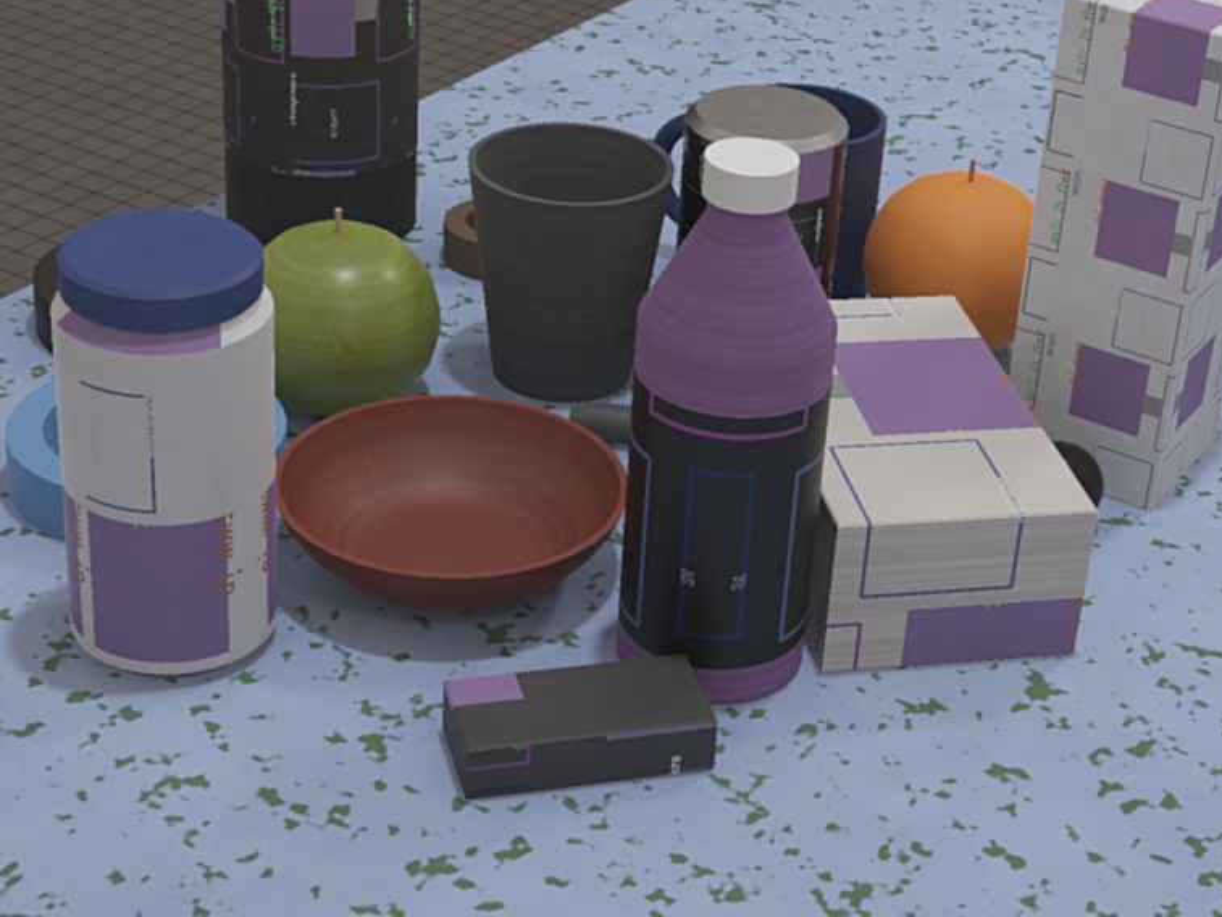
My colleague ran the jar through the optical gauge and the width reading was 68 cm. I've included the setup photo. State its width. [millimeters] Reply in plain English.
That 68 cm doesn't fit this picture. I'd estimate 68 millimeters.
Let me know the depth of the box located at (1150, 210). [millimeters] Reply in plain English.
The box located at (1150, 210) sits about 930 millimeters away.
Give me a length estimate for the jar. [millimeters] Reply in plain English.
Looks like 155 millimeters.
